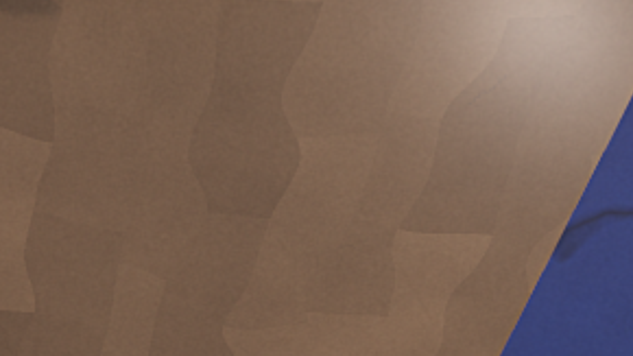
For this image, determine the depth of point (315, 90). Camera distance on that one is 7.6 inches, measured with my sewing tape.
7.6 inches.
